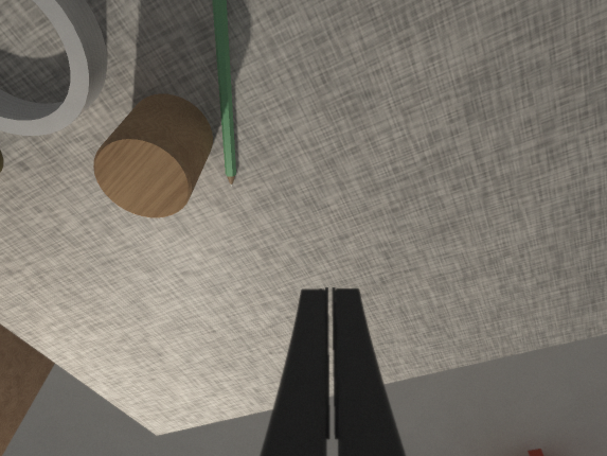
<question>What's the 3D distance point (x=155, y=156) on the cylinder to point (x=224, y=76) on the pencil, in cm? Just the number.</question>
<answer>6.2</answer>
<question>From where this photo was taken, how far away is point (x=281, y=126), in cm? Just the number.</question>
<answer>27</answer>
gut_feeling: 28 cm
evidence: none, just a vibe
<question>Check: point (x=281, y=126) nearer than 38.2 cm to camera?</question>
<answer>Yes</answer>
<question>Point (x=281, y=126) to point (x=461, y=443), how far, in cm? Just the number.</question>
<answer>216.9</answer>
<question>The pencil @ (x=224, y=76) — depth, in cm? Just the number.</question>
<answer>24.6</answer>
